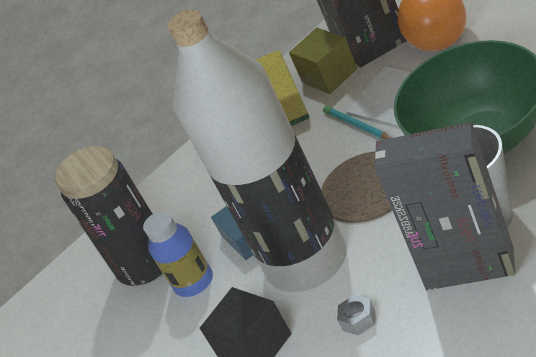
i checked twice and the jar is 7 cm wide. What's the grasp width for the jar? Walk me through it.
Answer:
True size = 7.0 cm (your figure)
No estimate is needed, so the answer is 7.0 cm.
